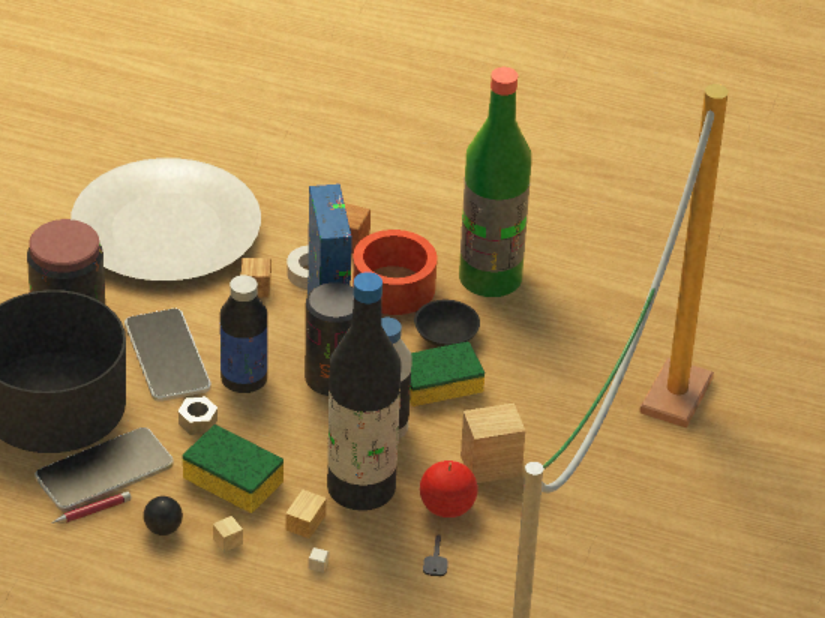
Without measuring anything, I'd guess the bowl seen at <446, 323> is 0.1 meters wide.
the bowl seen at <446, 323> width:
0.08 meters
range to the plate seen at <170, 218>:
3.59 meters
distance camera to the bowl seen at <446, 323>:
3.46 meters
